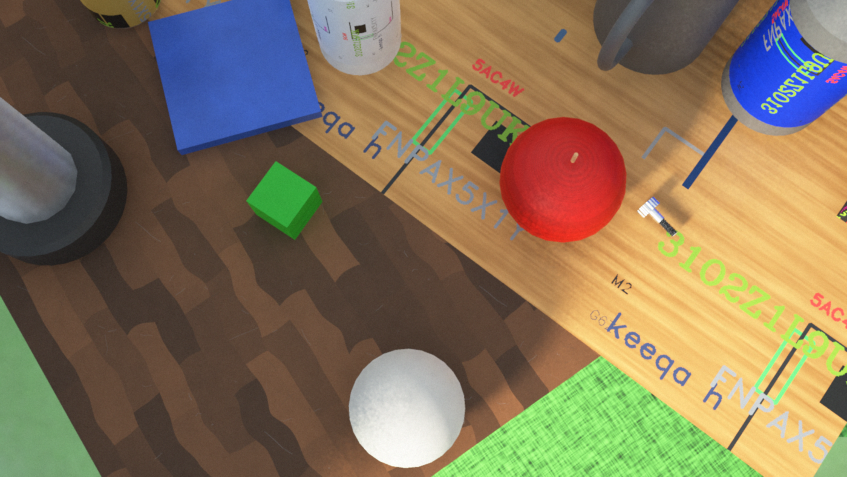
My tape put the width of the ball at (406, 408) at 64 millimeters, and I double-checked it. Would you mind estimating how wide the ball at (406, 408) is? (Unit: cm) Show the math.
Physical size = 6.4 cm (given)
Answer: 6.4 cm
